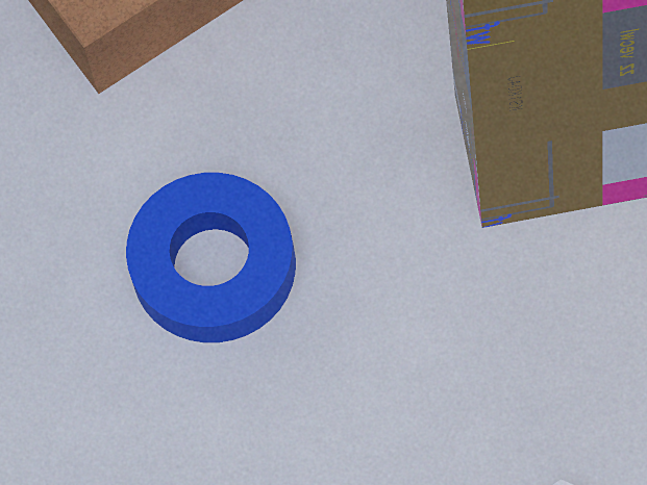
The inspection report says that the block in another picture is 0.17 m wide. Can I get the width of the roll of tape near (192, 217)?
About 0.07 m.
